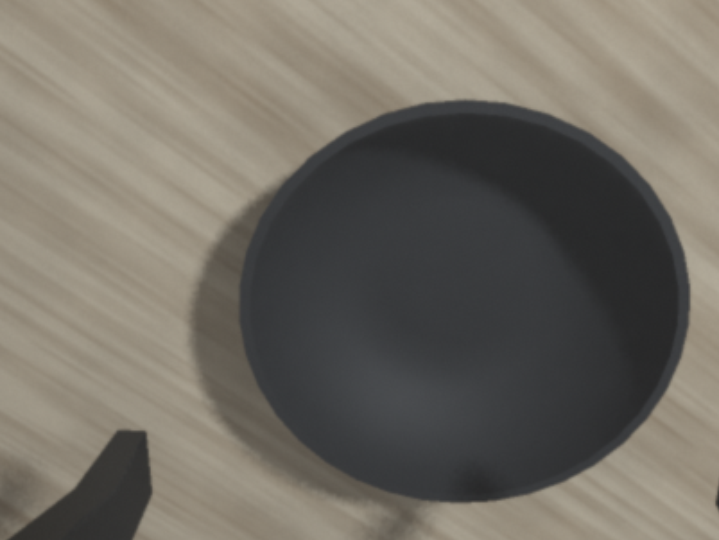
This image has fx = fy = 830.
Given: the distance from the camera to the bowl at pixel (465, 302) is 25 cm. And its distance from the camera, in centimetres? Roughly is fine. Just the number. 25
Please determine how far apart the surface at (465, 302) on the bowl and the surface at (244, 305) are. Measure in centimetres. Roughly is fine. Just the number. 7
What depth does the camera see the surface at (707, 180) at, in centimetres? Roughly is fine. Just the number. 23
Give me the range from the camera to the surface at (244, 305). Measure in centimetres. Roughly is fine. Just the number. 22
